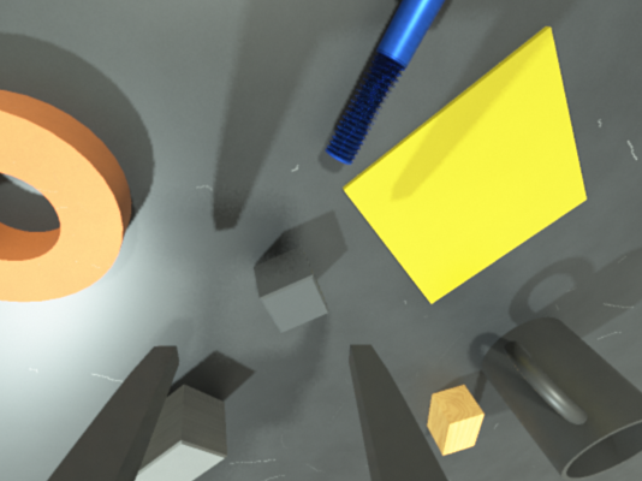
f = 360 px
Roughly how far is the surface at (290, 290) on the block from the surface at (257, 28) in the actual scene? Approximately 9.4cm.
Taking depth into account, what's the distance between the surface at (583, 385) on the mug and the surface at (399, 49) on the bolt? Approximately 21.2cm.
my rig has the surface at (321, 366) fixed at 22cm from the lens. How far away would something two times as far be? 44cm.
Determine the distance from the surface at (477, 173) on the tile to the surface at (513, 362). Approximately 11.4cm.
